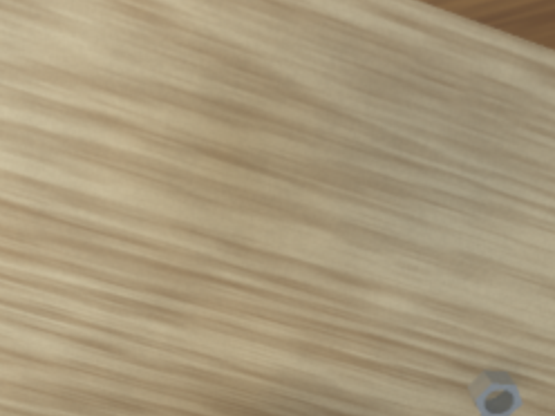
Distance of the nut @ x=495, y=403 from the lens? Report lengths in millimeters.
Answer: 155 millimetres
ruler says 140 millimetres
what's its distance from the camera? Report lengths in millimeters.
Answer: 140 millimetres
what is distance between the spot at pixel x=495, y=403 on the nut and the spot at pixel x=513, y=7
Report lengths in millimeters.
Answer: 81 millimetres
